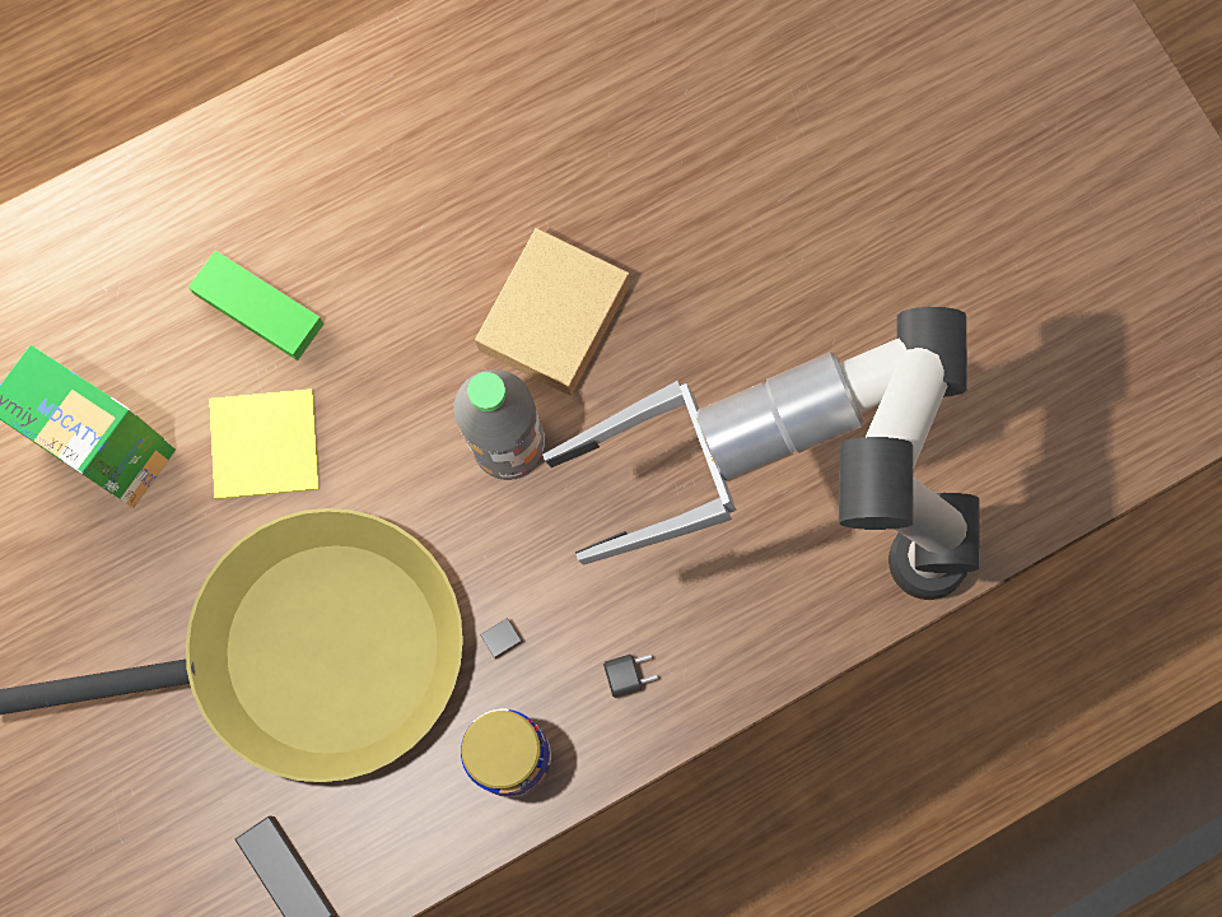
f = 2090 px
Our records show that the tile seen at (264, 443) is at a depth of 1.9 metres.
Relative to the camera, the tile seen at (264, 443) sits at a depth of 1.9 metres.
